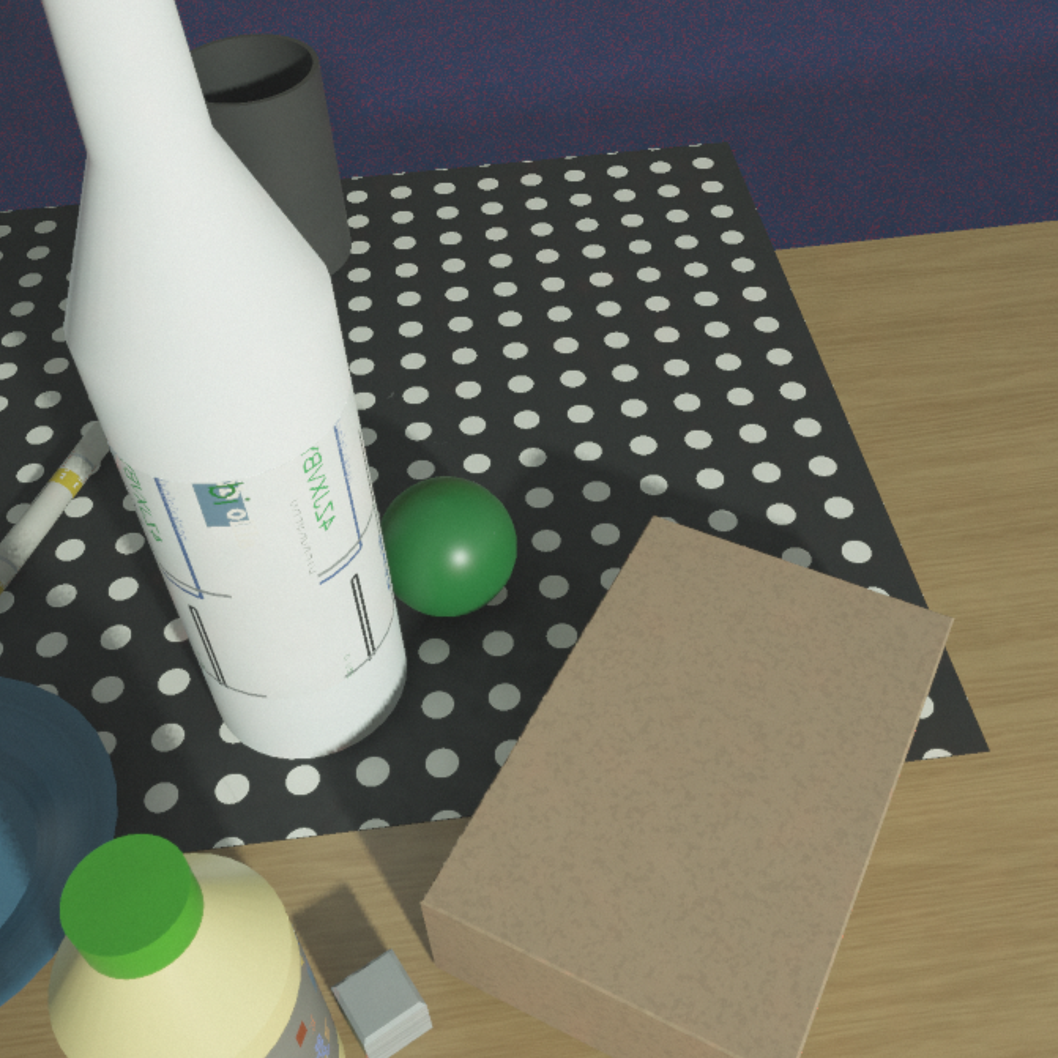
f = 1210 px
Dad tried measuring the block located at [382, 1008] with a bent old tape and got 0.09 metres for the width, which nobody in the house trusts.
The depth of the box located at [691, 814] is 0.38 metres.
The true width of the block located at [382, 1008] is 0.02 metres.
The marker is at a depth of 0.53 metres.
